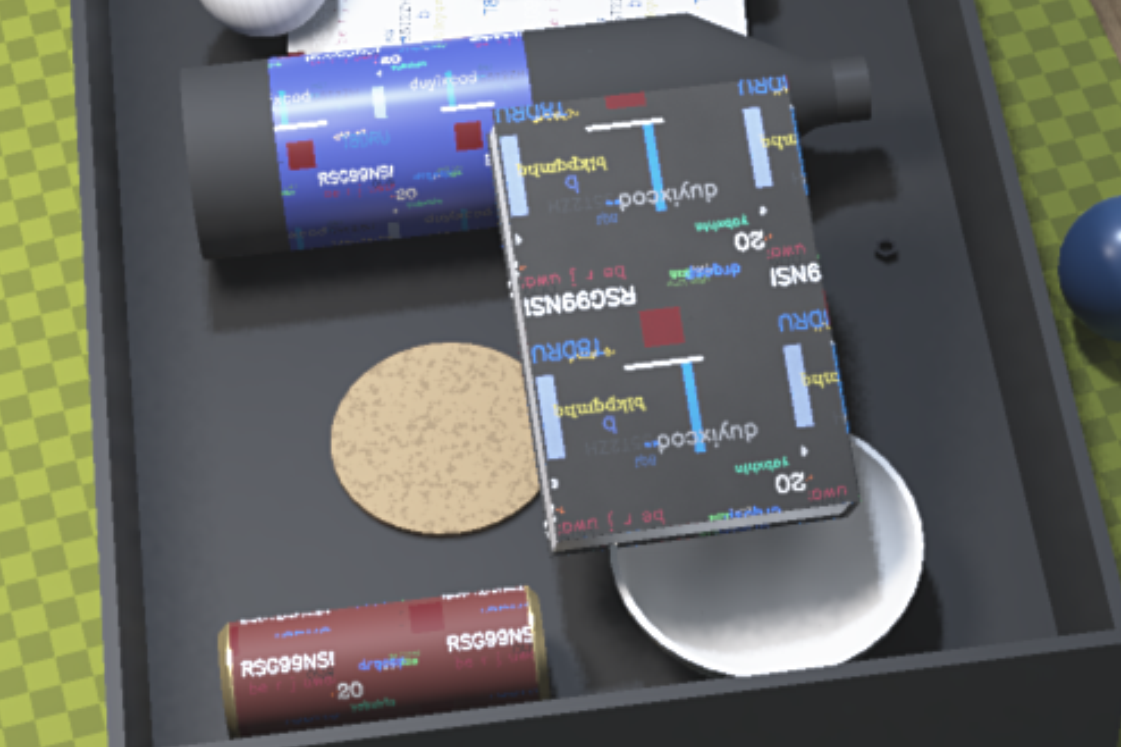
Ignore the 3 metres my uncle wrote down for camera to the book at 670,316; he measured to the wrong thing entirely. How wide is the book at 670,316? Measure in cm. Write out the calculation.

Distance from the camera ~ 155.1 cm
Edges: (518, 336), (821, 290)
Span in the image = sqrt((821 - 518)**2 + (336 - 290)**2) = 306 px
Focal length ~ 3670 px
True span = distance from the camera * span in the image / focal length = 155.1 * 306 / 3670 = 12.9 cm
